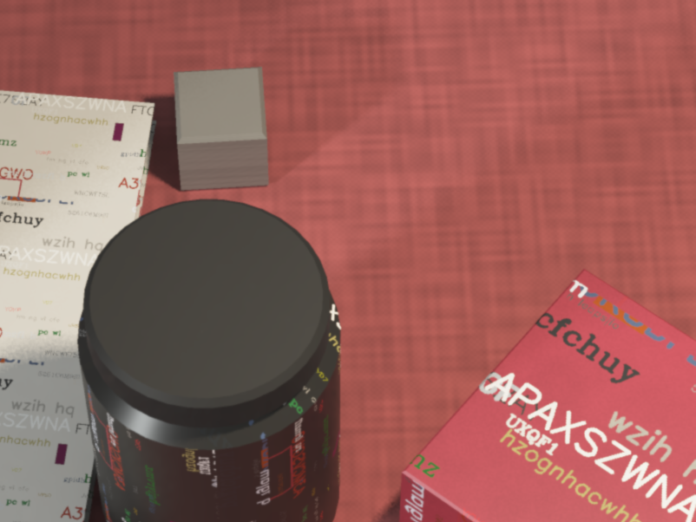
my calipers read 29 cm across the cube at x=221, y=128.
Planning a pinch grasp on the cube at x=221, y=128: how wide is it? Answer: 29 cm can't be right. It looks like about 29 millimeters.
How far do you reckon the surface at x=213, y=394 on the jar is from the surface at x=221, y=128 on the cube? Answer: 175 millimeters
